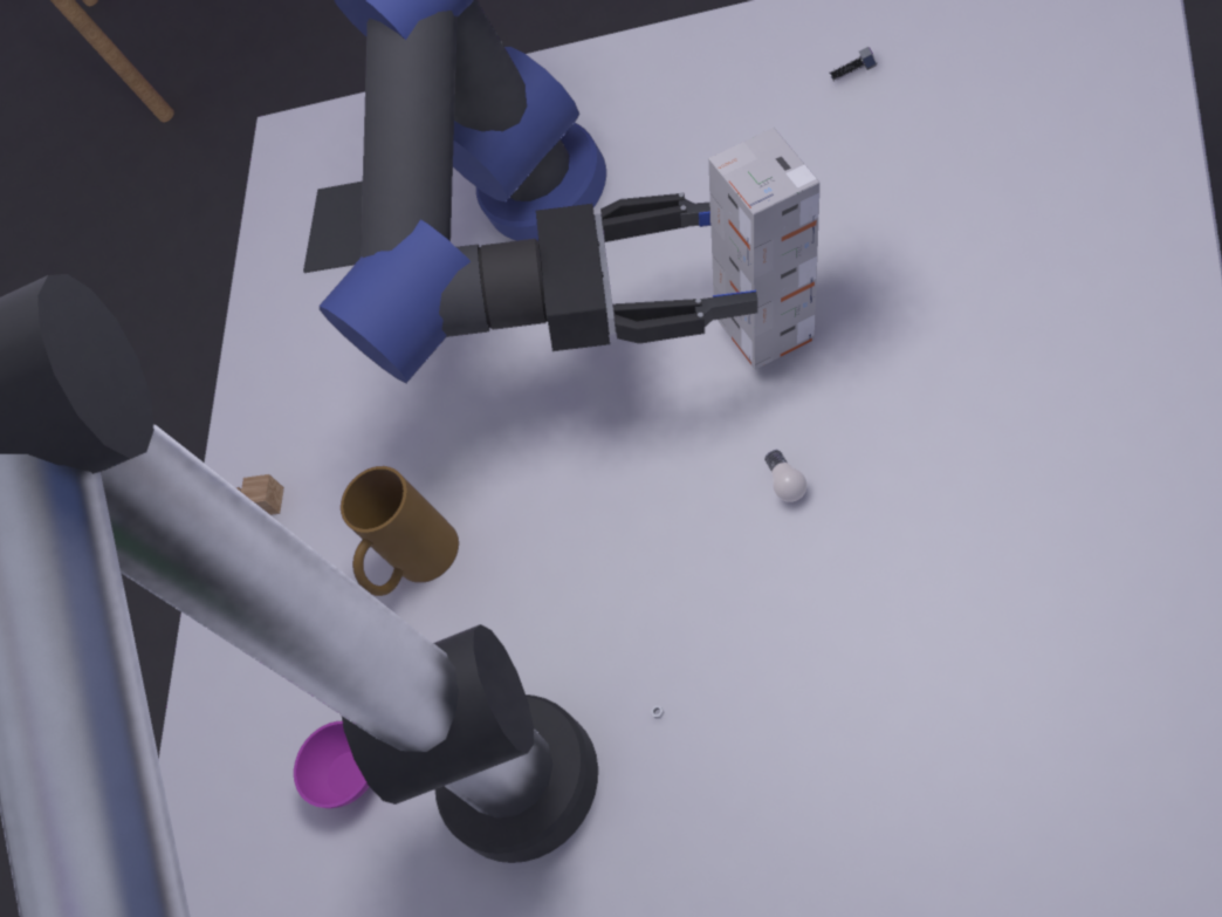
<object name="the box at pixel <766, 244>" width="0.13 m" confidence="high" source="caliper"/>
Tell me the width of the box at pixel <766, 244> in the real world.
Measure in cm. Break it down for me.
Real span: about 13.0 cm (your figure)
There's nothing to calculate: the width is 13.0 cm.
